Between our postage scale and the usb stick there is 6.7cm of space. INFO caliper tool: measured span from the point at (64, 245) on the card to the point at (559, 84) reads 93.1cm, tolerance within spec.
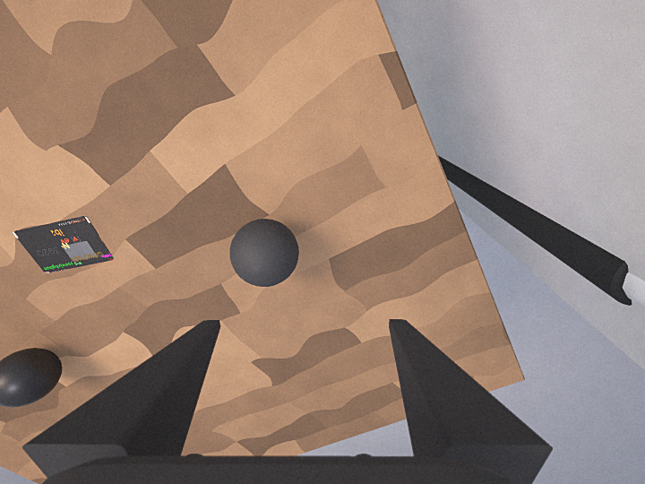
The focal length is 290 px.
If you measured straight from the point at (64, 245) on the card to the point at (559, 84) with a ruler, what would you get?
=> In the real scene, the point at (64, 245) on the card and the point at (559, 84) are separated by 93.1cm, point to point.
